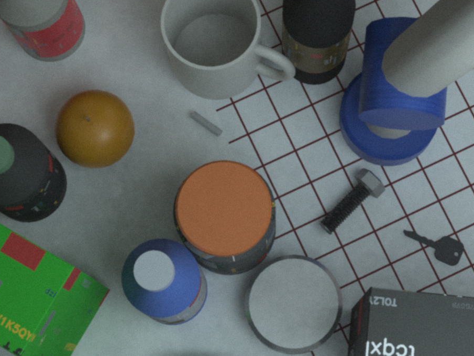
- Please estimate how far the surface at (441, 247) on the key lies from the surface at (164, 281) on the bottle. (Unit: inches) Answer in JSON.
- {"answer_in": 11.3}
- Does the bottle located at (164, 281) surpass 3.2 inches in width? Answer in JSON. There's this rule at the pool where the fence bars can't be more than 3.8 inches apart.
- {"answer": false}
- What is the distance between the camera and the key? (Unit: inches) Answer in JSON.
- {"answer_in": 41.1}
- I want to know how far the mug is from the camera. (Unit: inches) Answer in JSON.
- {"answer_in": 42.6}
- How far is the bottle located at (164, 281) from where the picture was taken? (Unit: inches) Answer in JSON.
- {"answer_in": 34.3}
